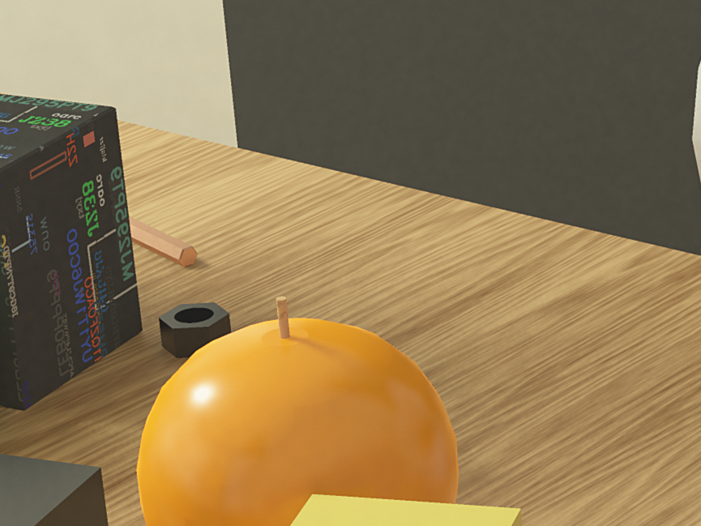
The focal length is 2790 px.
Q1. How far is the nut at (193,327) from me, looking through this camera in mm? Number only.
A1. 857

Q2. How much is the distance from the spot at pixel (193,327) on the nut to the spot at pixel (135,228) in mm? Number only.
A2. 104

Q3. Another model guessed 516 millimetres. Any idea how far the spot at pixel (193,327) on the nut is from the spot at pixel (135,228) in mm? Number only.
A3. 104

